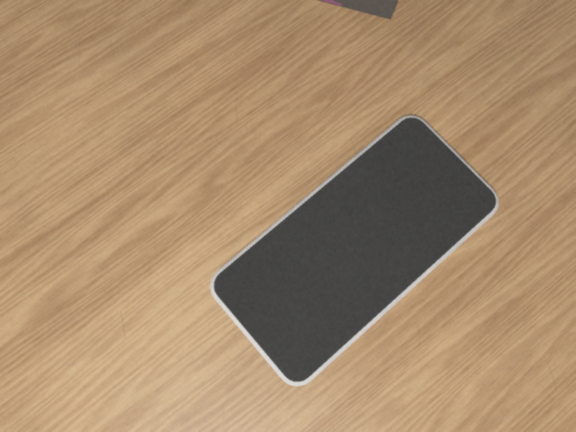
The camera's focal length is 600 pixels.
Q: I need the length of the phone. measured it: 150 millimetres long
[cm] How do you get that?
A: True size = 15.0 cm (given)
There's nothing to calculate: the length is 15.0 cm.
